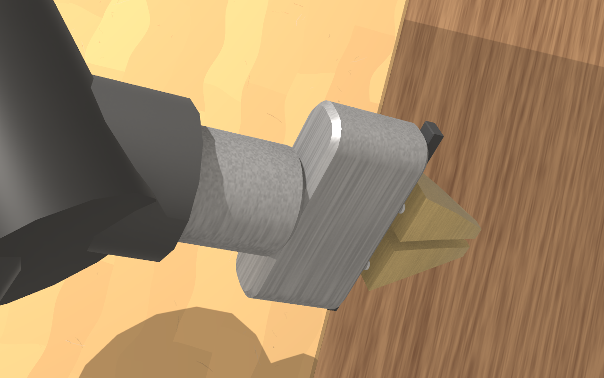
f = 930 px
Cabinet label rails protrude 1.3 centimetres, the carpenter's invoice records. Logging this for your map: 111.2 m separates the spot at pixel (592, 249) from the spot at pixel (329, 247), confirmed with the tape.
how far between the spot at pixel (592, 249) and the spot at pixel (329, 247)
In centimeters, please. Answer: 111.2 m can't be right. It looks like about 111.2 centimetres.
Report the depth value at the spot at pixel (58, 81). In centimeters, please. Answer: Approx. 32.4 centimetres
